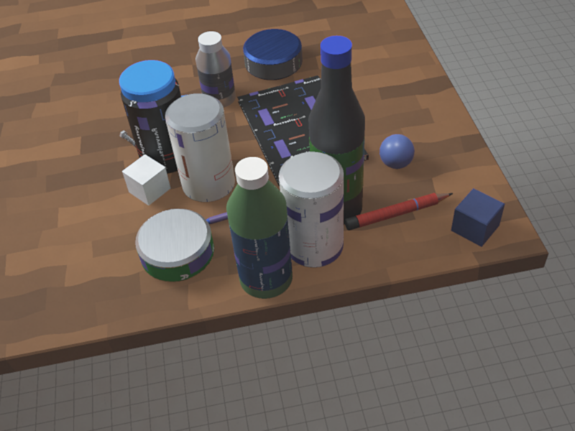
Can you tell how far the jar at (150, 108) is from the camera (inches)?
approximately 32.1 inches
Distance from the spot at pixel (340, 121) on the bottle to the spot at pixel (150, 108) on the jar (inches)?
approximately 9.3 inches
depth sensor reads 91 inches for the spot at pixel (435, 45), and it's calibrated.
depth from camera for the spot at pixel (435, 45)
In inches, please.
91 inches
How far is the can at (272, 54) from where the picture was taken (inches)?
approximately 39.4 inches
